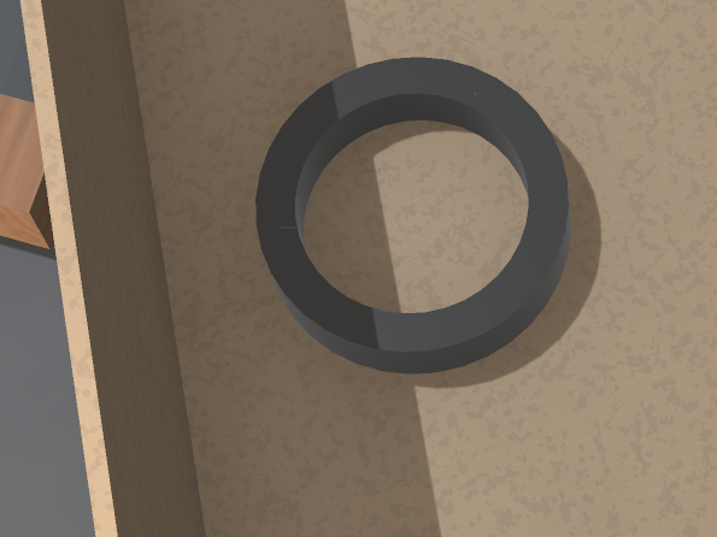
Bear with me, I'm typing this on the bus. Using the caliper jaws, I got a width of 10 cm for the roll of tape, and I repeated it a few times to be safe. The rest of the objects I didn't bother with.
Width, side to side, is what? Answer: 10 cm
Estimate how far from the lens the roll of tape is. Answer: 107 cm
